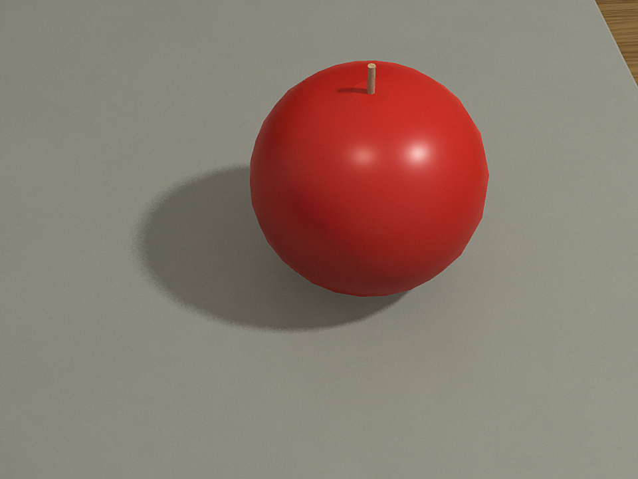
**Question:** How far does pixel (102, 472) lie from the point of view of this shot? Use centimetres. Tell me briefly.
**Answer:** About 30.4 cm.

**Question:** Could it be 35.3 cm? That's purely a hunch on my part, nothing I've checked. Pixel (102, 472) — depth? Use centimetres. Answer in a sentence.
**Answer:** The depth is 30.4 cm.

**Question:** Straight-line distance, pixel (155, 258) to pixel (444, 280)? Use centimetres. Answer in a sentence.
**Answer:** They're about 10.7 cm apart.

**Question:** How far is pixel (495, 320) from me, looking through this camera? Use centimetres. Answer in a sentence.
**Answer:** I'd estimate 34.3 cm.

